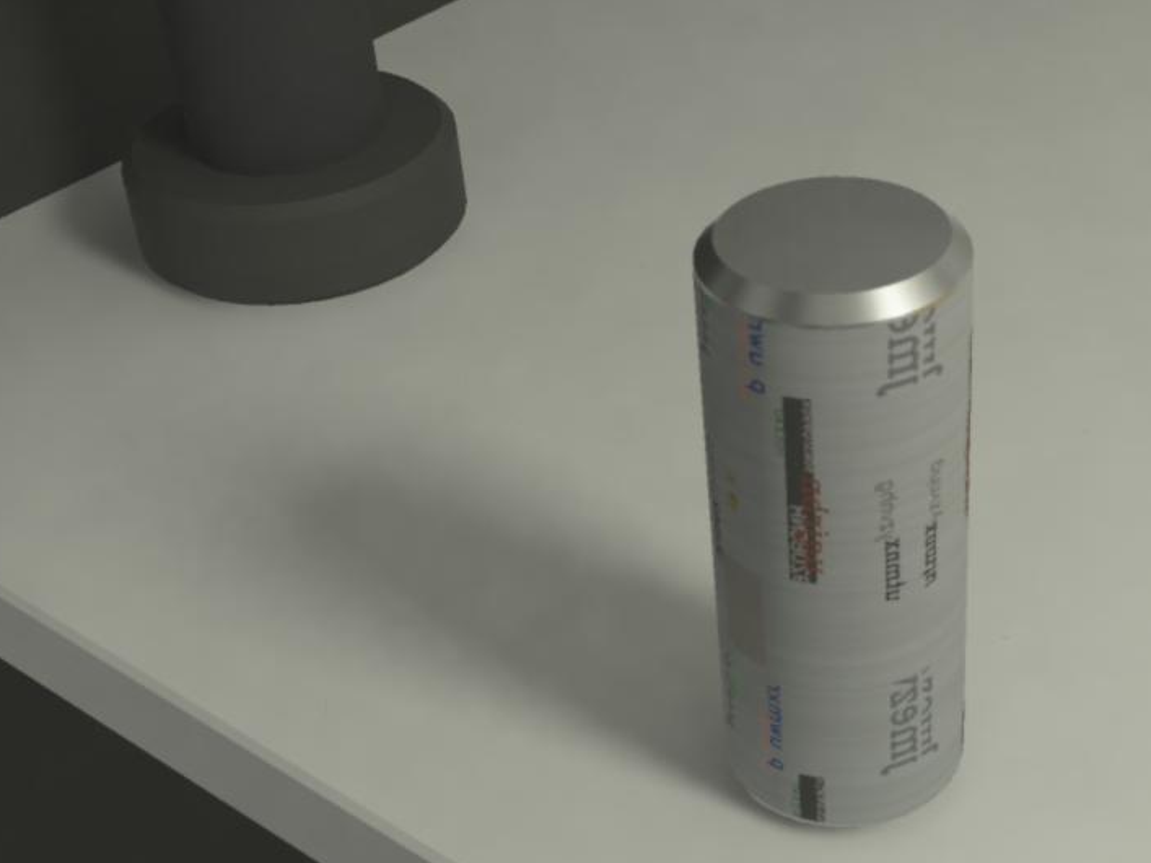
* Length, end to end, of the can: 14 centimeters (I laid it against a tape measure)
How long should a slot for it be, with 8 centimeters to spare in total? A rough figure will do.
Going by the figure you gave, it's 22 centimeters.
